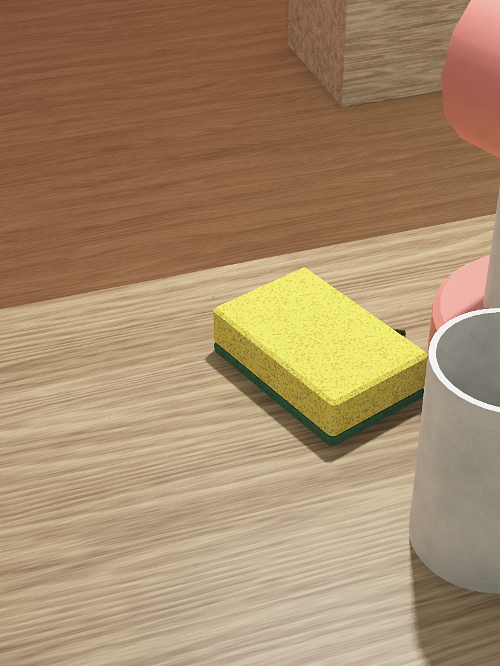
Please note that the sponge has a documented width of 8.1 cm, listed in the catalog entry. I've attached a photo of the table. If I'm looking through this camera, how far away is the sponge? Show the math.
Real span ~ 8.1 cm (your figure)
Edge pixels: (277, 402), (358, 305)
Span in pixels = sqrt((358 - 277)**2 + (402 - 305)**2) = 126 px
Focal length ~ 1210 px
Distance = focal length * real span / span in pixels = 1210 * 8.1 / 126 = 77.8 cm
